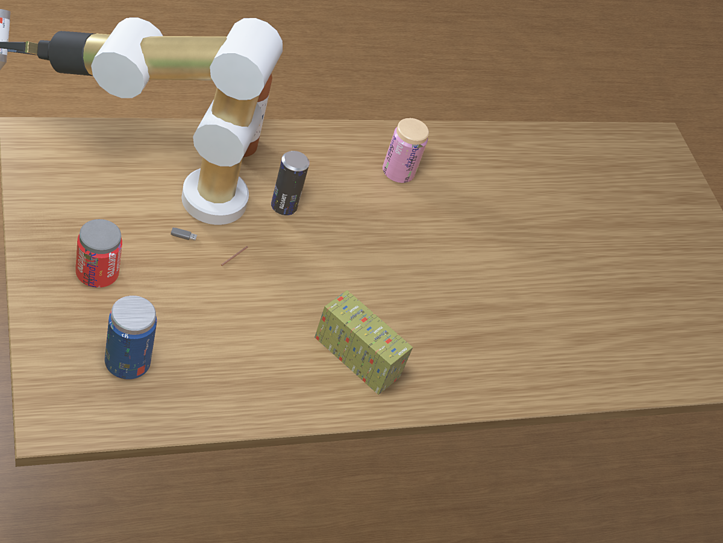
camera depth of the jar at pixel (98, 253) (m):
2
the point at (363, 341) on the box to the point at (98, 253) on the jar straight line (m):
0.5
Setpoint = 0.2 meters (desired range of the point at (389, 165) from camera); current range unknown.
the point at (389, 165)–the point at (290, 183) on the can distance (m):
0.3
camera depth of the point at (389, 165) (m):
2.4
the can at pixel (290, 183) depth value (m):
2.2
